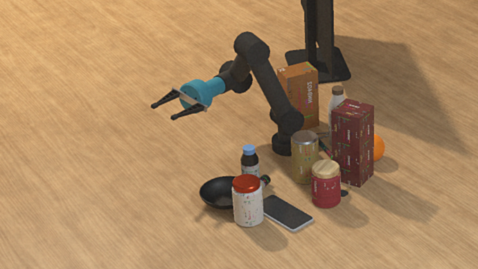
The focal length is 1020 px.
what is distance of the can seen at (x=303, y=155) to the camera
Maybe 2.45m.
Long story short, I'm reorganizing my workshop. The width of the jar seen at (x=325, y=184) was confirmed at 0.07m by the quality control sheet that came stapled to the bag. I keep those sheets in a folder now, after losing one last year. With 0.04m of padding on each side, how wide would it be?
It works out to 0.15m.
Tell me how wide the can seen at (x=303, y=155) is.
0.07m
